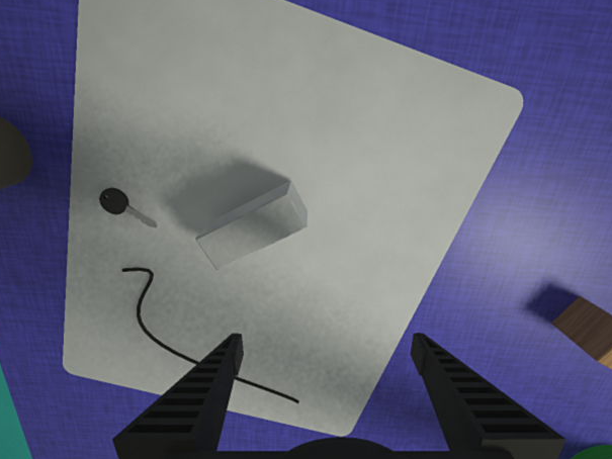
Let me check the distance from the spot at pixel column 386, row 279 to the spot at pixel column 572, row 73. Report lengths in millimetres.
Roughly 229 millimeters in a straight line.
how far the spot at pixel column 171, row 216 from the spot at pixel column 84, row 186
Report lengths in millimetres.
Somewhere around 80 millimeters.
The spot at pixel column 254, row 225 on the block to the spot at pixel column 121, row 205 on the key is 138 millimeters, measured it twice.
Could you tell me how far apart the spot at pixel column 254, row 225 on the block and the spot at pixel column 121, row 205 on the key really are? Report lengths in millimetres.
From what you told me, 138 millimeters.
